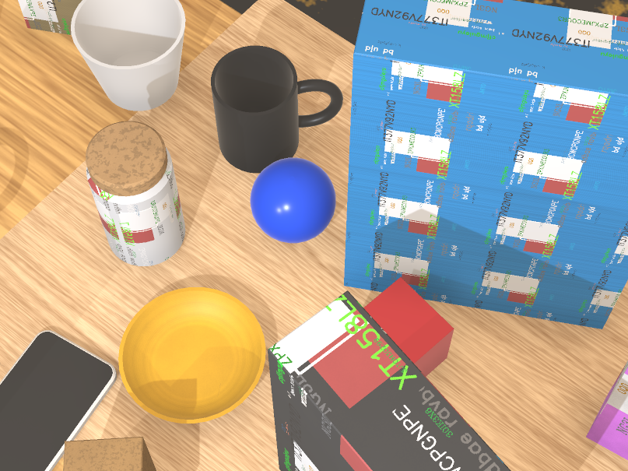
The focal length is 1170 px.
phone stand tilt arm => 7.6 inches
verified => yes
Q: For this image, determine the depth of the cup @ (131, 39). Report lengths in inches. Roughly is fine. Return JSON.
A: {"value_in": 40}
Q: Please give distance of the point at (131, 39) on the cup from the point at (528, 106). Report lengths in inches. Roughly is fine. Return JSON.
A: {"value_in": 18}
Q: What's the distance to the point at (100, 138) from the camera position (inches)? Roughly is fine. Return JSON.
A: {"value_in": 33}
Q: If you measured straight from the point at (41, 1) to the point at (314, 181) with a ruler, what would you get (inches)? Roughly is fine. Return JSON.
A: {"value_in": 12}
